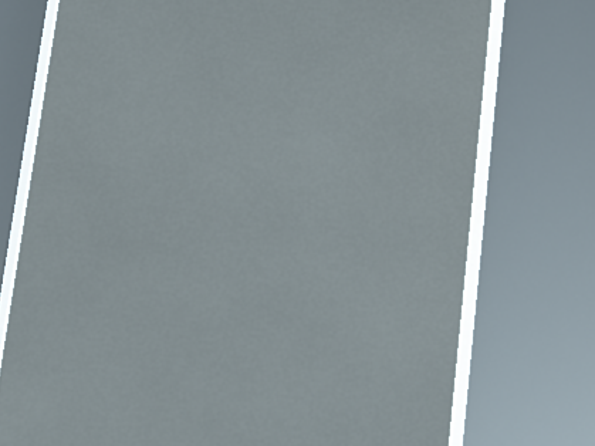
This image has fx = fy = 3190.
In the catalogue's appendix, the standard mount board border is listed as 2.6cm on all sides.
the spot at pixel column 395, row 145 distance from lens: 50cm.
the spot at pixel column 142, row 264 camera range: 50cm.
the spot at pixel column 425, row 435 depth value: 48cm.
